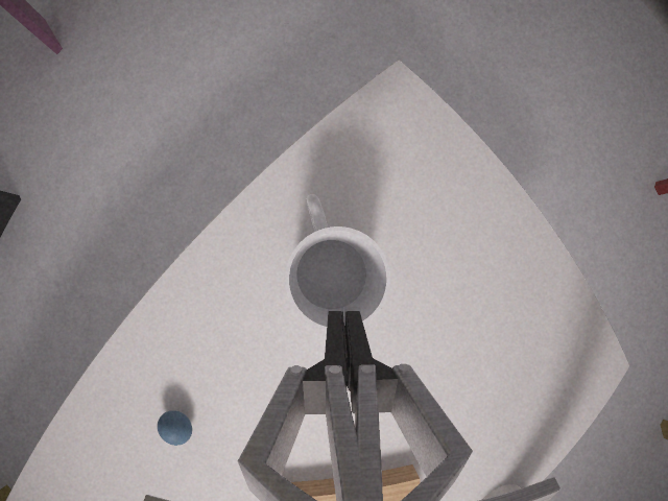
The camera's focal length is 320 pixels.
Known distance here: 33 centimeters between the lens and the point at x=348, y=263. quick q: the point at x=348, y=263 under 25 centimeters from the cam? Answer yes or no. no
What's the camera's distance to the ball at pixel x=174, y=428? about 28 centimeters
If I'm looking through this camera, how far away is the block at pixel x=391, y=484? about 29 centimeters
